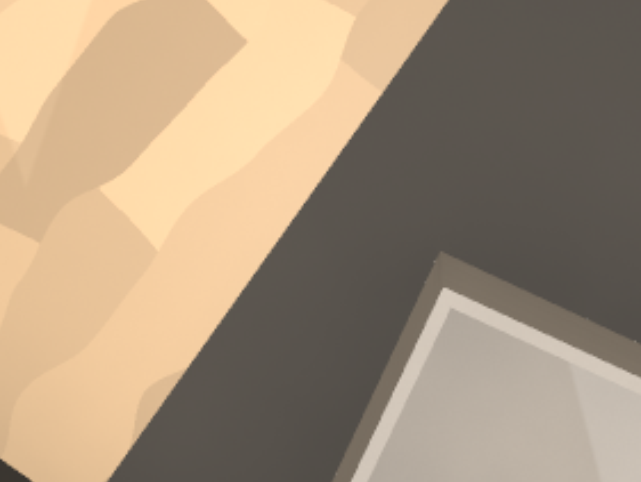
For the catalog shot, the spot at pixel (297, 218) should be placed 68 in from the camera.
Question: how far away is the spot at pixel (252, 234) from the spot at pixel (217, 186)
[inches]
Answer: Around 0.5 in

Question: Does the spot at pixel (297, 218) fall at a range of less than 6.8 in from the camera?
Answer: No

